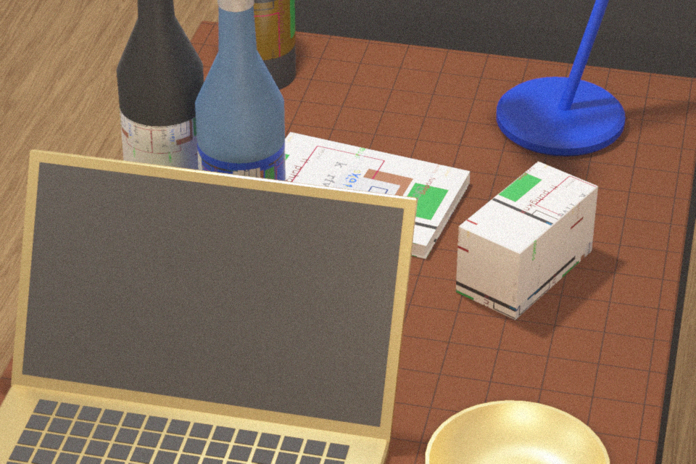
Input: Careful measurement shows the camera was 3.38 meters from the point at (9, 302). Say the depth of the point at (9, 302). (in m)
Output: 3.38 meters
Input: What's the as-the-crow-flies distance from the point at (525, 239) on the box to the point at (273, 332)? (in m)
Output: 0.29 meters
